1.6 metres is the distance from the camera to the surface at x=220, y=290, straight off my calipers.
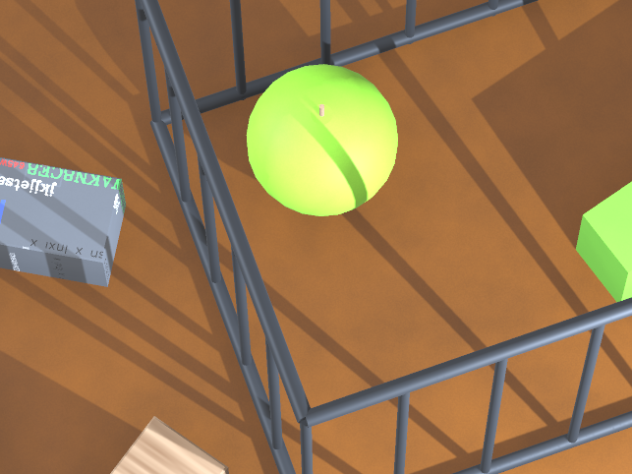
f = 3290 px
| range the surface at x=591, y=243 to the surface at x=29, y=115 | 0.3 metres |
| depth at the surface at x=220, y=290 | 1.6 metres |
